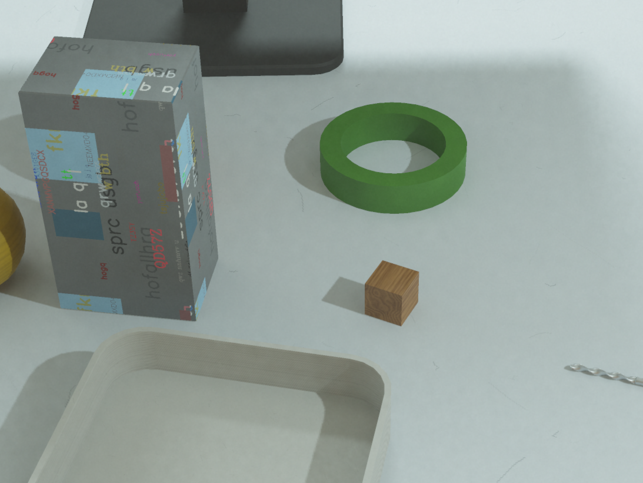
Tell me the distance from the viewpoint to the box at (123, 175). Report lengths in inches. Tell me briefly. The box at (123, 175) sits about 29.5 inches away.
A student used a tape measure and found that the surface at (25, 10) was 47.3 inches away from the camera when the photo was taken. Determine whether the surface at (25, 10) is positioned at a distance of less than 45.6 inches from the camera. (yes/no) no
